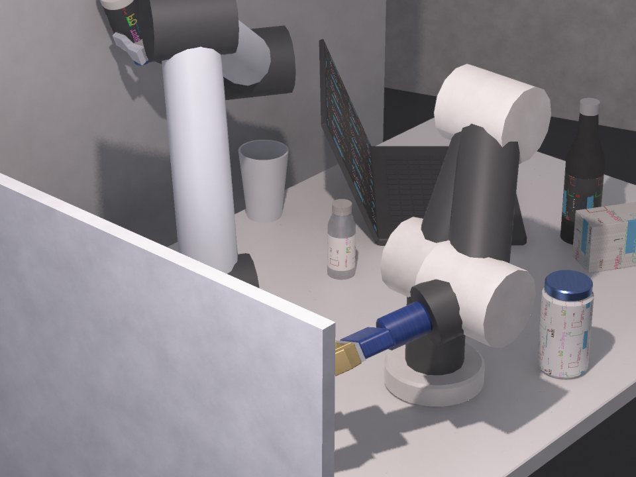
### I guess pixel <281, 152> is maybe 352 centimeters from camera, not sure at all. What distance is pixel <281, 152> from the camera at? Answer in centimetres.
288

